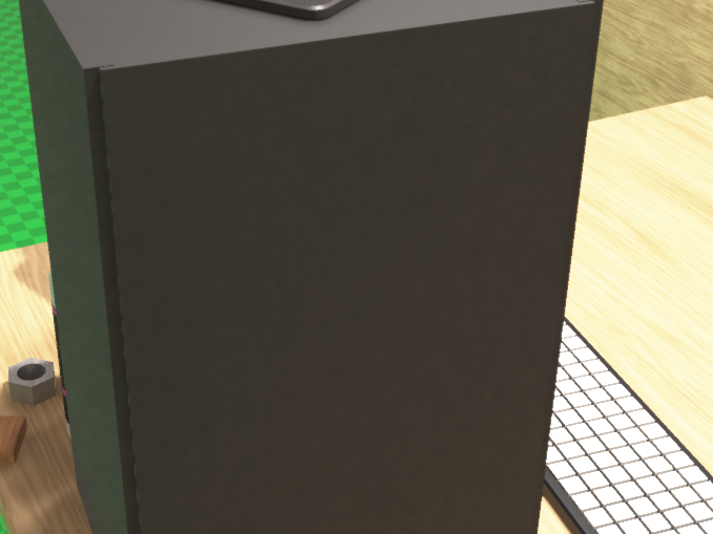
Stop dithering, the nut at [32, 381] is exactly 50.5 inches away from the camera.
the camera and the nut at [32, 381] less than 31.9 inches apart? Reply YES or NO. NO.
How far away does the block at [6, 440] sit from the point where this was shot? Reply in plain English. The distance from the camera to the block at [6, 440] is 47.8 inches.
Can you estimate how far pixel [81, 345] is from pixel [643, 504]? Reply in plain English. Going straight from pixel [643, 504] to pixel [81, 345] covers 21 inches.
